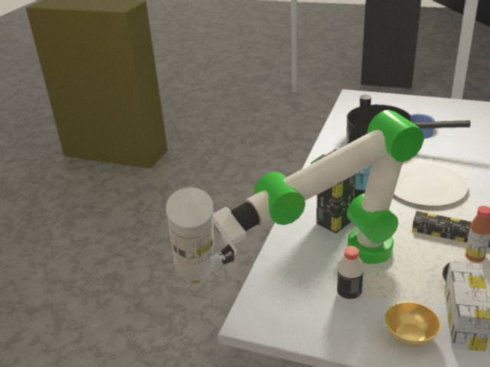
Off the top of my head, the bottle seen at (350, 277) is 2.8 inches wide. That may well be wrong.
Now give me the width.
Approx. 2 inches
